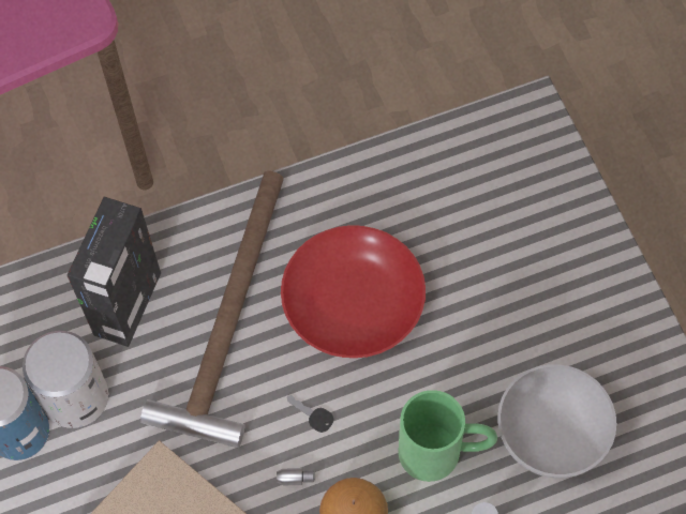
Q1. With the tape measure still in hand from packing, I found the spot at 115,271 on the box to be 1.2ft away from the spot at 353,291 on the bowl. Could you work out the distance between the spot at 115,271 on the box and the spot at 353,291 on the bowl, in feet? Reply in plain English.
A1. 1.2ft

